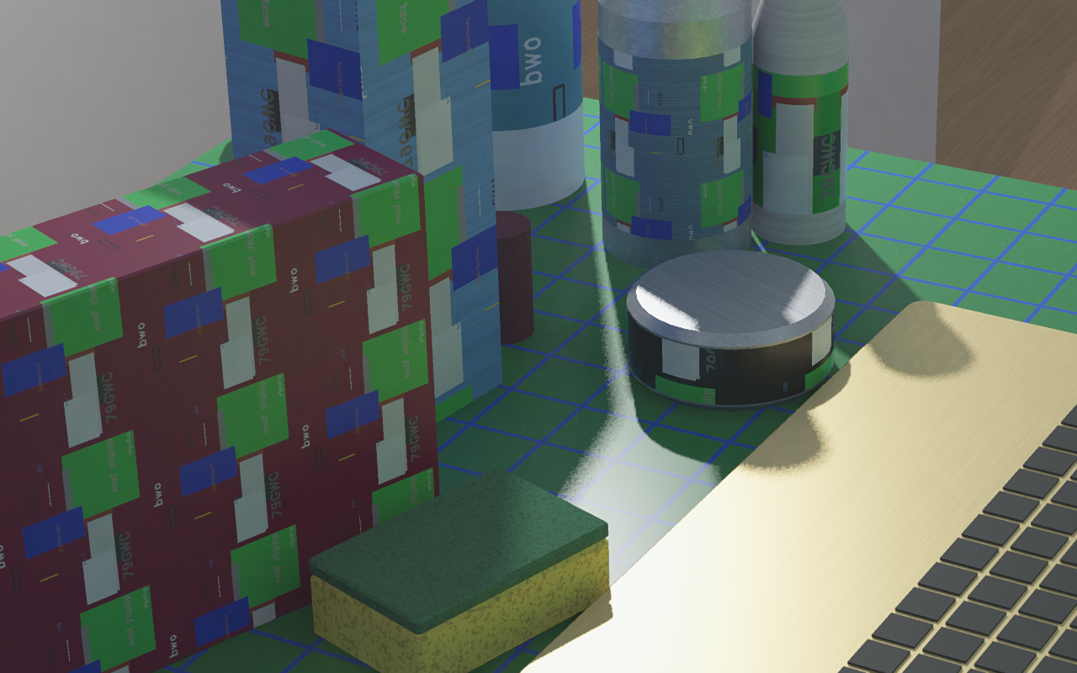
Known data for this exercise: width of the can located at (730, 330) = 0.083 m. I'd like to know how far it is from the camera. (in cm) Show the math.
Real size = 8.3 cm, as given
Edge pixels: (627, 330), (834, 330)
Size in pixels = 834 - 627 = 207 px
Focal length ≈ 2950 px
Depth = focal length * real size / size in pixels = 2950 * 8.3 / 207 = 118.3 cm
